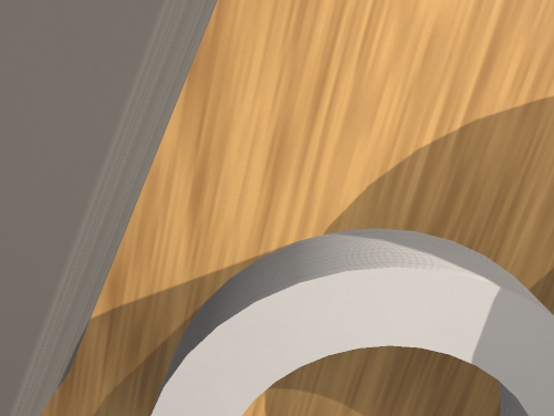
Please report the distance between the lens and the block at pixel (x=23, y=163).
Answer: 7.6 cm
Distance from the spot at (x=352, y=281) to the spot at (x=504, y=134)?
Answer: 5.1 cm
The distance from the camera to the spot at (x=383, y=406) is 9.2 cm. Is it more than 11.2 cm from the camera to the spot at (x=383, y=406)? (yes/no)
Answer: no
